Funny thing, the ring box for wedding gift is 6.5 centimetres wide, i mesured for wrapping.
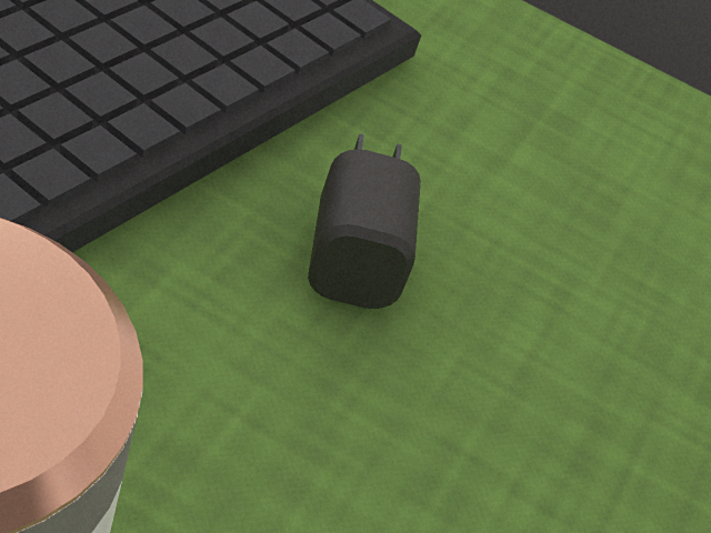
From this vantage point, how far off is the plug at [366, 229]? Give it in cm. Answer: approximately 37 cm
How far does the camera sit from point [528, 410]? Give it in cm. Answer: approximately 38.1 cm
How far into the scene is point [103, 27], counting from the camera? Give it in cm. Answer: approximately 42.8 cm
